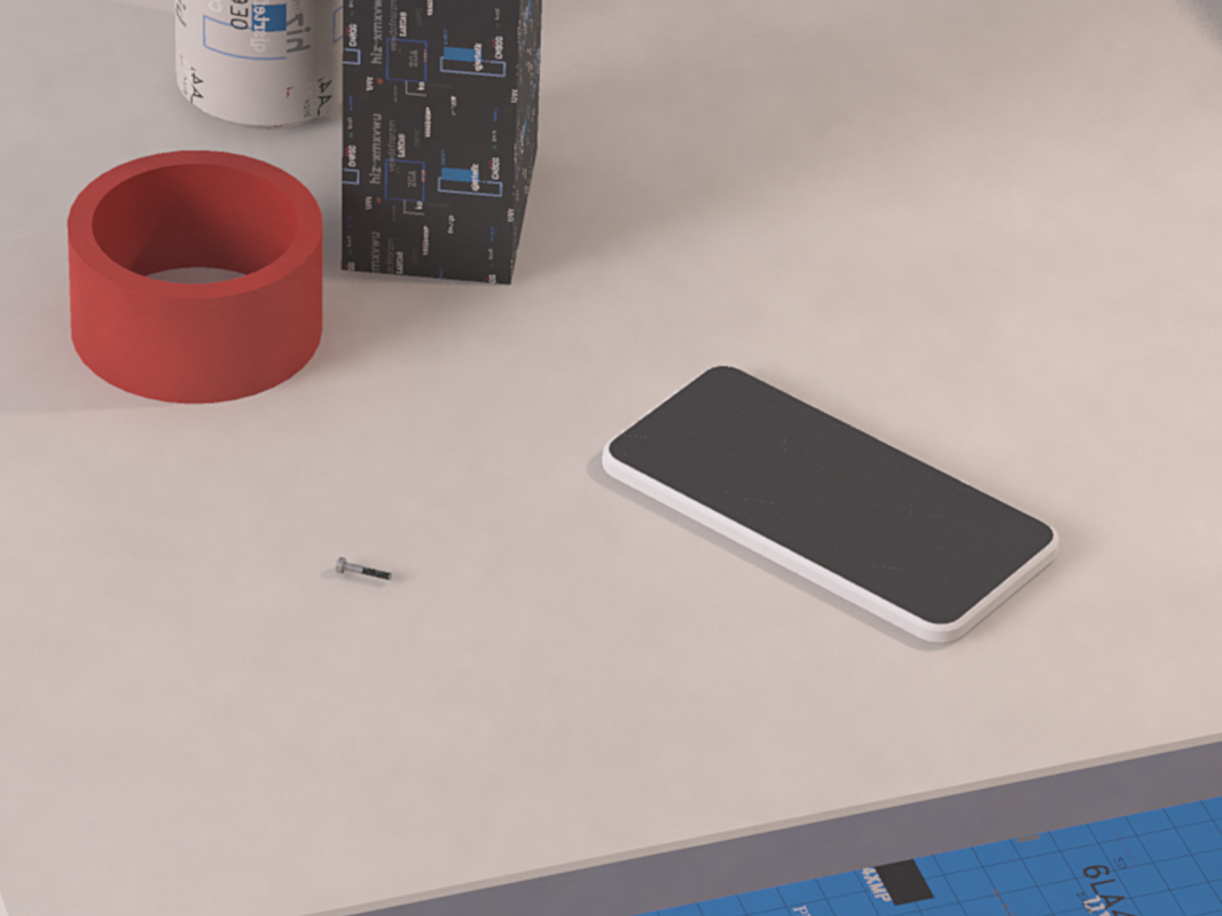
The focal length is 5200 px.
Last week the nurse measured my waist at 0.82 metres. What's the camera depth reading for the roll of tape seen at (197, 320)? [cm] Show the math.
Actual span ~ 9.3 cm
Edges: (69, 277), (322, 277)
Apparent span = 322 - 69 = 253 px
Distance = focal length * actual span / apparent span = 5200 * 9.3 / 253 = 191.1 cm
